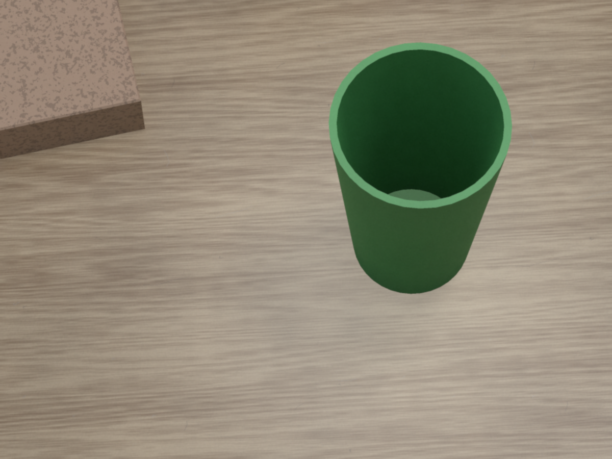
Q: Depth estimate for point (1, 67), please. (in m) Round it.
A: around 1.12 m
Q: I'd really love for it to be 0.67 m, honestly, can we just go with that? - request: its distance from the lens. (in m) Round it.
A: around 1.12 m
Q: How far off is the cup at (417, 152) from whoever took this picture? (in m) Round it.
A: around 1.1 m
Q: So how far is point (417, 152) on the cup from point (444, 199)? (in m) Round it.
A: around 0.1 m
